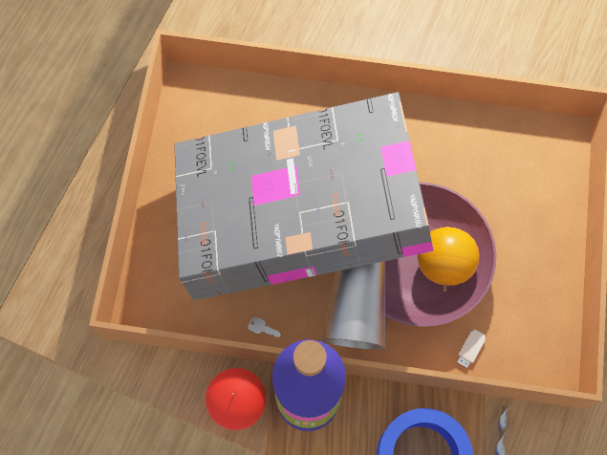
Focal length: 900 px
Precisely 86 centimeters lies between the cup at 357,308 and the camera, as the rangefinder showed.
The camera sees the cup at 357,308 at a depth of 86 centimeters.
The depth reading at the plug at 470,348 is 94 centimeters.
